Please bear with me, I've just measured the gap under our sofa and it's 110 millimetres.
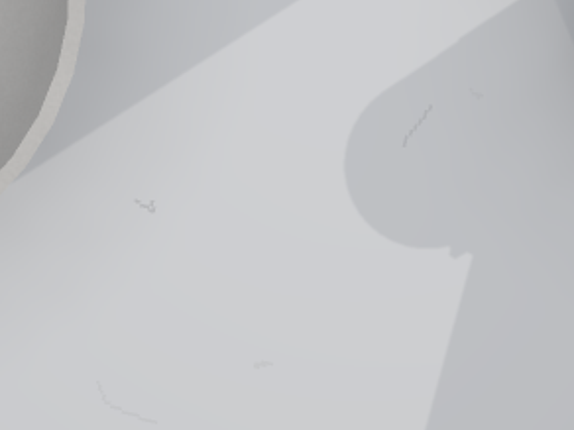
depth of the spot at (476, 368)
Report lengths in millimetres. 257 millimetres
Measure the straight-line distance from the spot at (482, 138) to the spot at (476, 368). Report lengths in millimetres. 49 millimetres
